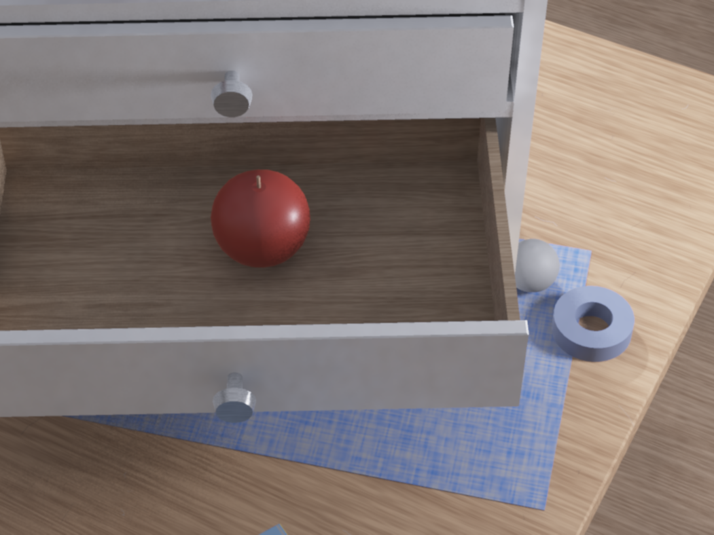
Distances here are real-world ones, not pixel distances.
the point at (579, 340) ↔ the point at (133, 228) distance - 402 millimeters
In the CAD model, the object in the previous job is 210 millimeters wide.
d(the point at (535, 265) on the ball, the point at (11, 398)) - 509 millimeters
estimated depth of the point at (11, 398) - 1105 millimeters
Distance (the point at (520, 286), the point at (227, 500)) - 318 millimeters
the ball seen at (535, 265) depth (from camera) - 1434 millimeters
